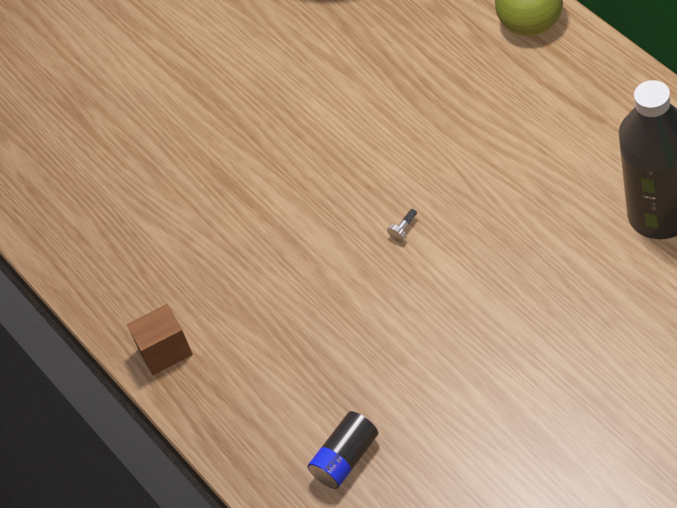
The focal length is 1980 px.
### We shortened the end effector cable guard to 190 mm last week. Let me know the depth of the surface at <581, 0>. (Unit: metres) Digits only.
2.74

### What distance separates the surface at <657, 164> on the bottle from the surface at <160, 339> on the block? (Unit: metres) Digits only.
0.47

